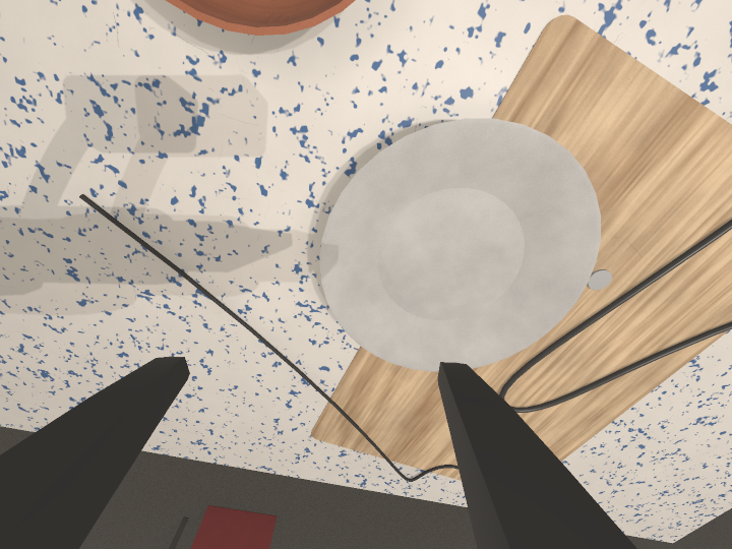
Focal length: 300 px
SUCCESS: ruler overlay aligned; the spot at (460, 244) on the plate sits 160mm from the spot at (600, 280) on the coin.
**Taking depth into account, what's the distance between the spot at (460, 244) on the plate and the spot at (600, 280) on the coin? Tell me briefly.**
It's 160mm.

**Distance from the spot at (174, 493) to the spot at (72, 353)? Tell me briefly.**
2647mm

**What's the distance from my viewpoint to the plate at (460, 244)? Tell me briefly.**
That's 293mm.

